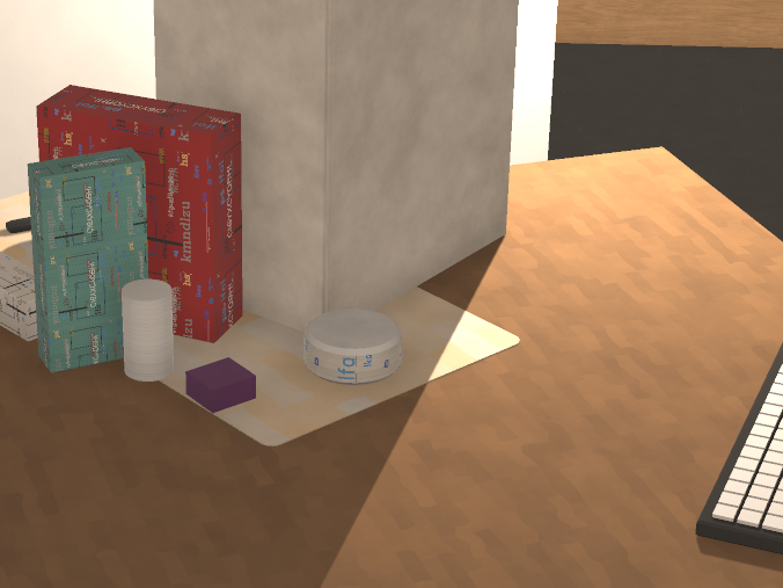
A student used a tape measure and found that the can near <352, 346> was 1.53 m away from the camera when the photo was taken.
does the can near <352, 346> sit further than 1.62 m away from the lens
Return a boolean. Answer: false
